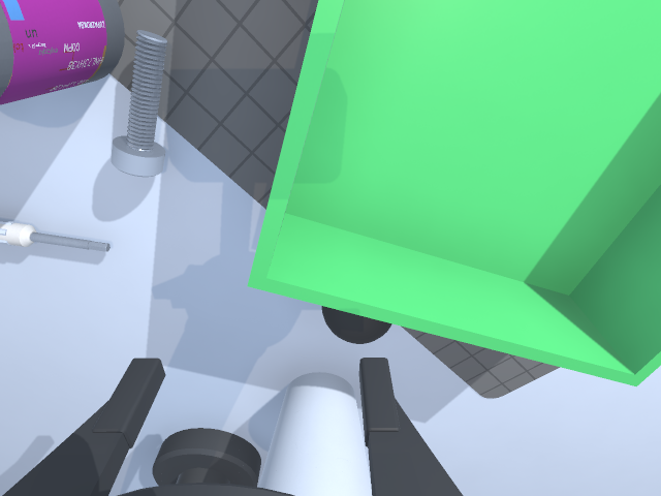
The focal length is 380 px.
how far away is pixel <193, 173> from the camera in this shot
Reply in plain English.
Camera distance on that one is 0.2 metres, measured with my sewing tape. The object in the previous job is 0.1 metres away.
In camera coordinates, pixel <193, 173> has a depth of 0.2 metres.

